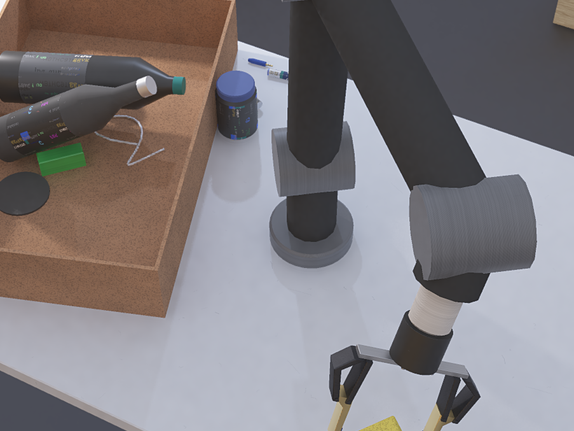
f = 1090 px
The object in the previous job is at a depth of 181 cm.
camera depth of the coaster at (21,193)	179 cm
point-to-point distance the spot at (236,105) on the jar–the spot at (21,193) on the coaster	38.1 cm
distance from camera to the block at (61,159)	179.8 cm
